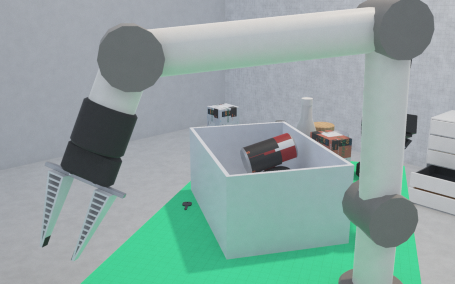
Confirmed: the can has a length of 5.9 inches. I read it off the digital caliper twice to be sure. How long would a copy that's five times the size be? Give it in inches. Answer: 29.5 inches
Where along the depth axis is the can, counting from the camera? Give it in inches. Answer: 50.2 inches
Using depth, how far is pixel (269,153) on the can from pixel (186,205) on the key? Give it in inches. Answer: 11.2 inches
